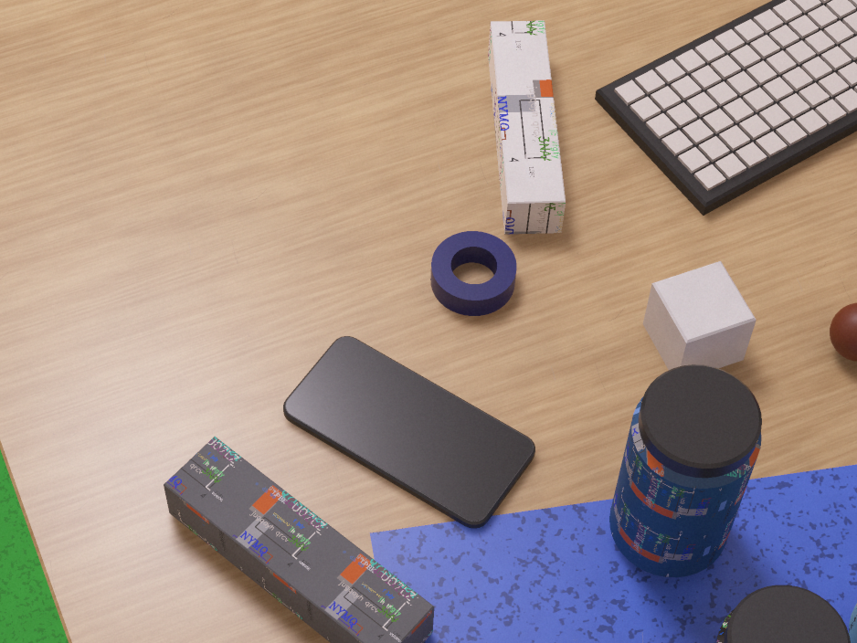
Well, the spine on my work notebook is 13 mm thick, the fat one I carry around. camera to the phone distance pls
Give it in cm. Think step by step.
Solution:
True size ≈ 15.8 cm
Edge pixels: (310, 370), (510, 489)
Apparent size = sqrt((510 - 310)^2 + (489 - 370)^2) = 233 px
Focal length ≈ 1780 px
Depth = focal length * true size / apparent size = 1780 * 15.8 / 233 = 120.7 cm
